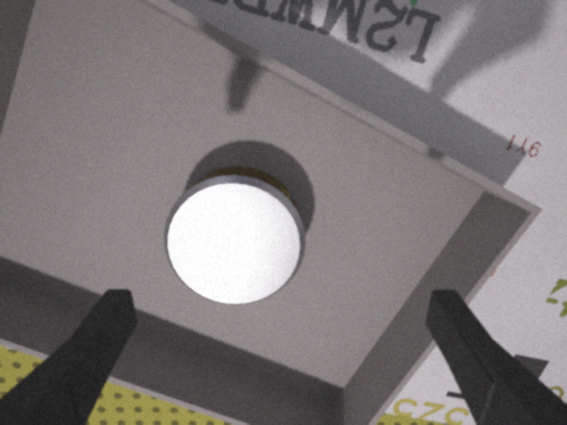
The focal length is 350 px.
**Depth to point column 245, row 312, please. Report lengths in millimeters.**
approximately 264 mm

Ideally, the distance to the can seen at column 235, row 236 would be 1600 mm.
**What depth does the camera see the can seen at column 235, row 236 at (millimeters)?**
approximately 205 mm

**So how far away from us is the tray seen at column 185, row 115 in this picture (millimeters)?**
approximately 216 mm

